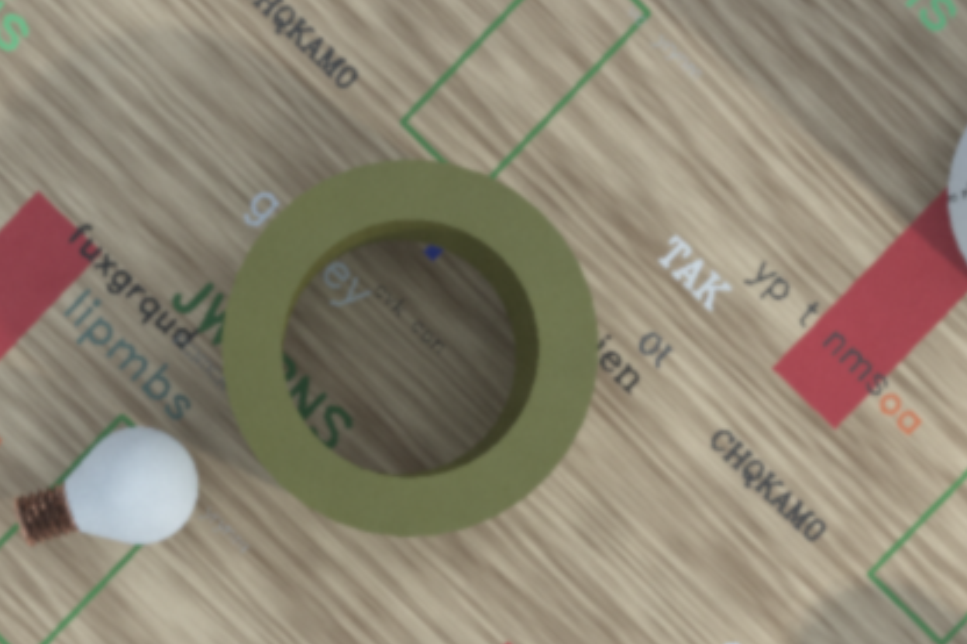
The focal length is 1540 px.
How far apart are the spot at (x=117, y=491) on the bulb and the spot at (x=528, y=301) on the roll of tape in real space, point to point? Roughly 5.3 inches in a straight line.
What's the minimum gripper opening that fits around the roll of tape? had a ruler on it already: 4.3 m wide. About 4.3 inches, going by the photo. Is 4.3 m a typo?
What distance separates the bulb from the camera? About 18.4 inches from the camera.
